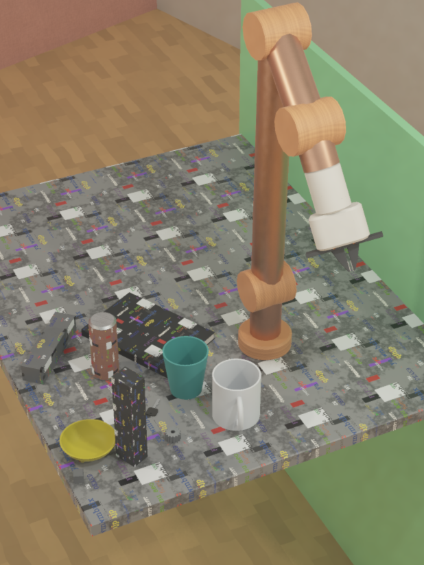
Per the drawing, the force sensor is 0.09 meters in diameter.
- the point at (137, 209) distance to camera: 3.02 meters
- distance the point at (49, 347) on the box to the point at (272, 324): 0.44 meters
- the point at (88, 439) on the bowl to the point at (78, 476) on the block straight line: 0.11 meters
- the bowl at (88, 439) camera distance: 2.41 meters
